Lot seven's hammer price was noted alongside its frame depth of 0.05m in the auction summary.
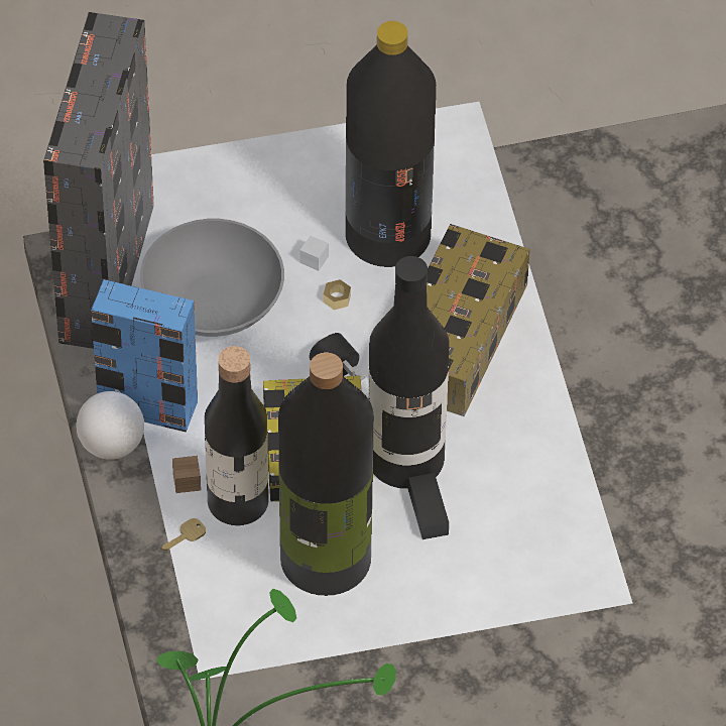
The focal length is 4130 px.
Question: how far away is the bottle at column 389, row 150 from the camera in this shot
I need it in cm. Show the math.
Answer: Actual size: about 8.7 cm
Edge pixels: (346, 143), (434, 144)
Size in pixels = sqrt((434 - 346)^2 + (144 - 143)^2) = 88 px
Distance = focal length * actual size / size in pixels = 4130 * 8.7 / 88 = 408.3 cm
